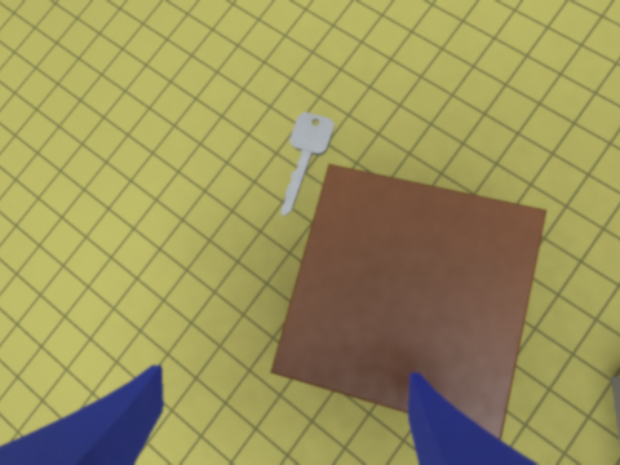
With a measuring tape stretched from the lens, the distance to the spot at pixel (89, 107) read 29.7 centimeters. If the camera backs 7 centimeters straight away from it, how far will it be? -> Going by the figure you gave, it's 36.7 centimeters.
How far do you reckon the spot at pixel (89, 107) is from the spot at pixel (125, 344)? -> It comes to 12.8 centimeters.
